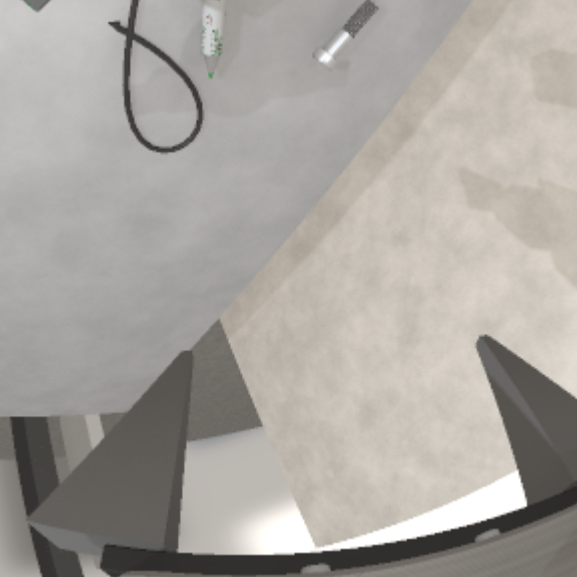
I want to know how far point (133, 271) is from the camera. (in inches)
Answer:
14.9
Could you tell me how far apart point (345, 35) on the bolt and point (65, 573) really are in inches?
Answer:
90.9
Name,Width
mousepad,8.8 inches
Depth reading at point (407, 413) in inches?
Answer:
25.8
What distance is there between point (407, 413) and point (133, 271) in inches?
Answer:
19.6
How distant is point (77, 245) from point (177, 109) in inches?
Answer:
5.9
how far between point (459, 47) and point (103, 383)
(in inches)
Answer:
30.6
